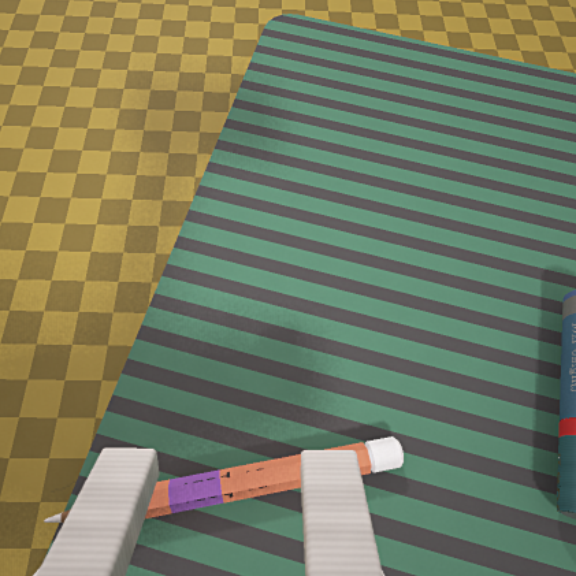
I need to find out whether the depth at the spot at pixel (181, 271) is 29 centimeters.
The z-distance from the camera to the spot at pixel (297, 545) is 12 centimeters.
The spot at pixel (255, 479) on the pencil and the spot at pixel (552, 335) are 11 centimeters apart.
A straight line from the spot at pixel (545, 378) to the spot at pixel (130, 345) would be 13 centimeters long.
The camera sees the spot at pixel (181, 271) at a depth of 15 centimeters.
